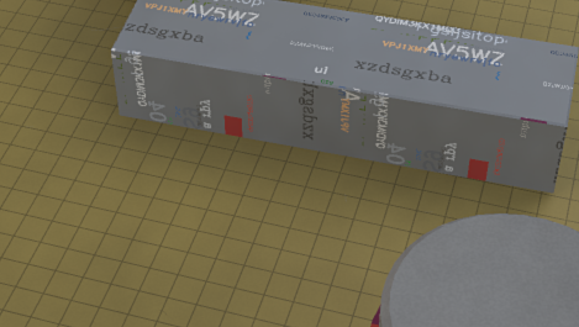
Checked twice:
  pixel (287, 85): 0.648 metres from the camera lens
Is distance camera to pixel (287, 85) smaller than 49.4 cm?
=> no
